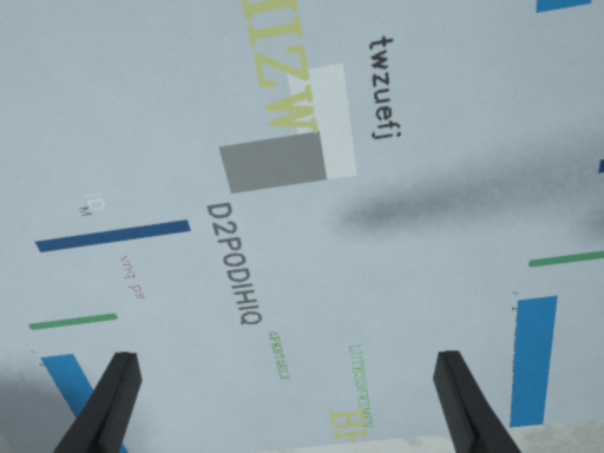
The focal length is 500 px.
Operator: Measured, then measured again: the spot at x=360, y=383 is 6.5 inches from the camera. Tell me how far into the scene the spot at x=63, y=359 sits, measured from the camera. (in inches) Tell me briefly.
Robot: Depth: 6.3 inches.
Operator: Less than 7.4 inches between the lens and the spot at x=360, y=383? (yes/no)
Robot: yes
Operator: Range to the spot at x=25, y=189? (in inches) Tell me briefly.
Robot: The camera is 5.1 inches from the spot at x=25, y=189.
